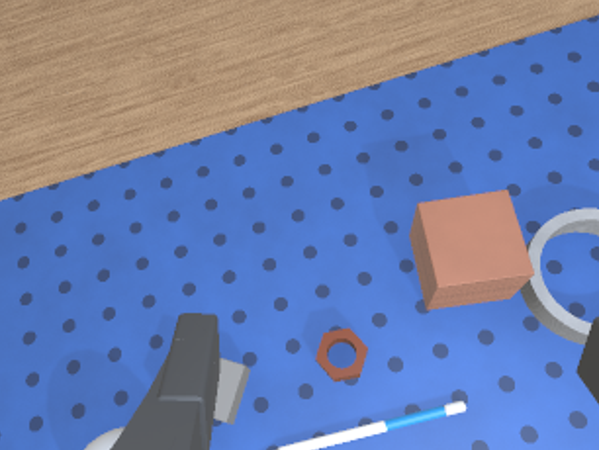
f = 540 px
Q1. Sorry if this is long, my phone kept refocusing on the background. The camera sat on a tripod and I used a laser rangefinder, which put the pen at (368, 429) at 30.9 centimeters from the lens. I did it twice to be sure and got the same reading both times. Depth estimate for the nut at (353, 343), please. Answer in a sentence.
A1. The depth is 32 centimeters.

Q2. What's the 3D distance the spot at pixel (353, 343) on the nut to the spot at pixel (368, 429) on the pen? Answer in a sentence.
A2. I get 4.9 centimeters.

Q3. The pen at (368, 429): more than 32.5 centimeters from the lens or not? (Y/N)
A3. N

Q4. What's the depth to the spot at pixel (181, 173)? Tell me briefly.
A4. Depth: 39.4 centimeters.

